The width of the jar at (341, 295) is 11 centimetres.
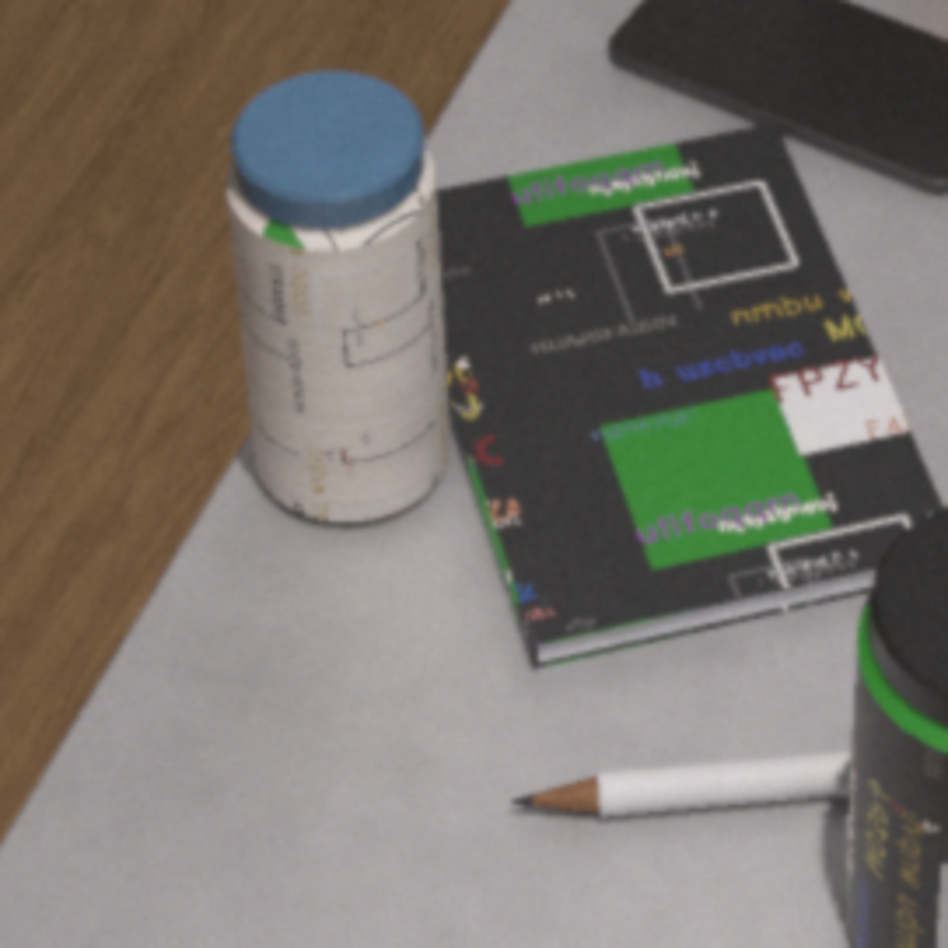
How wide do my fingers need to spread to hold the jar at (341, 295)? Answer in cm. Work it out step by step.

Actual size = 11.0 cm, as given
There's nothing to calculate: the width is 11.0 cm.
